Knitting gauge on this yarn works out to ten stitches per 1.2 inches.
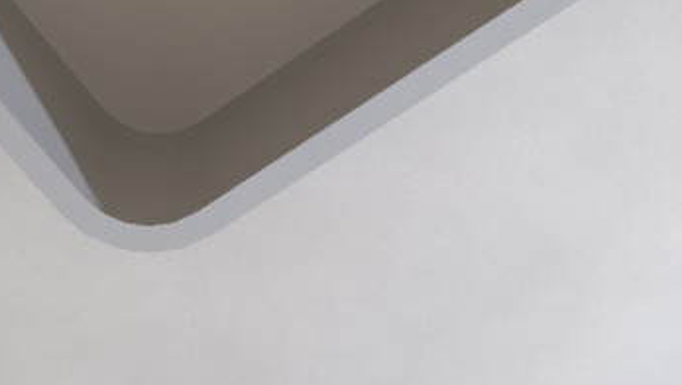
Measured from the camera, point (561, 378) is 11 inches away.
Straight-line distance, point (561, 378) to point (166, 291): 3 inches.
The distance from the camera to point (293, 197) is 10 inches.
